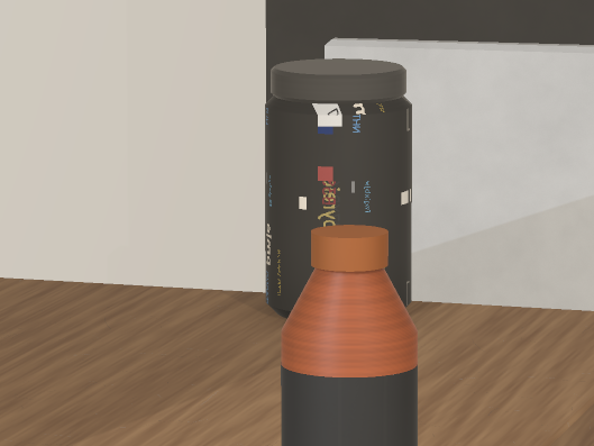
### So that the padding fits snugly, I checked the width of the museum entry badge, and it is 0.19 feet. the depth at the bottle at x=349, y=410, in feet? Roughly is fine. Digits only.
5

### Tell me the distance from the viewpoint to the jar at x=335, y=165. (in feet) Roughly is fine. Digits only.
6

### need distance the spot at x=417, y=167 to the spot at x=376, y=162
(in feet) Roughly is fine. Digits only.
4

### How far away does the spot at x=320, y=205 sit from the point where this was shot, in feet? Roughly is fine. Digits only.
6

